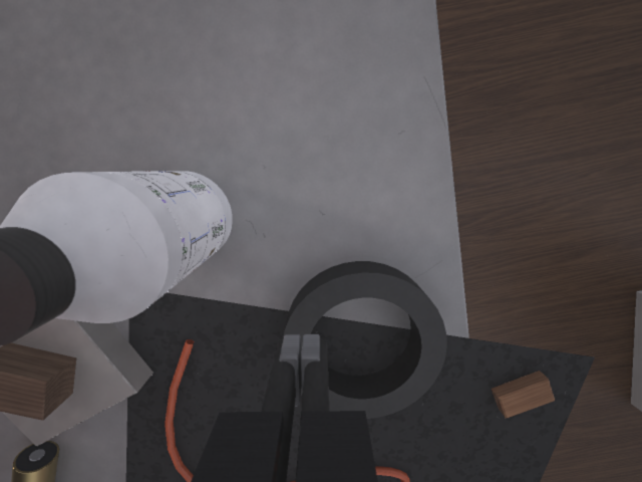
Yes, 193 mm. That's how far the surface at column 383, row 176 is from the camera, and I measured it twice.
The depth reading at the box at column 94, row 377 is 200 mm.
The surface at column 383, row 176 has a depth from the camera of 193 mm.
